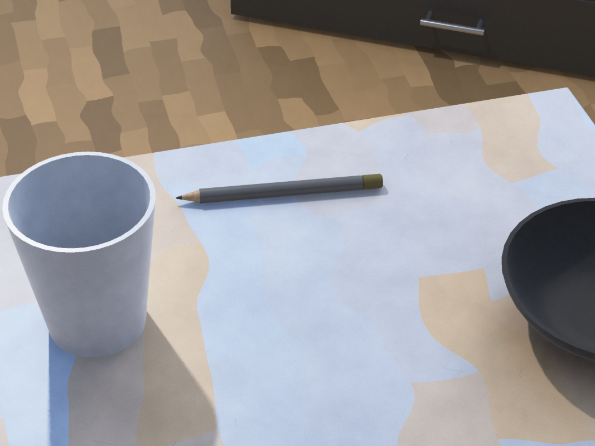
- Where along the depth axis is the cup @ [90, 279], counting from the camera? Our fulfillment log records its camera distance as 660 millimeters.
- 660 millimeters
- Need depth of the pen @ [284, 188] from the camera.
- ~818 millimeters
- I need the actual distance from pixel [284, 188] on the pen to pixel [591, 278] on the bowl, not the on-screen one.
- ~210 millimeters
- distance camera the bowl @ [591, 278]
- ~764 millimeters
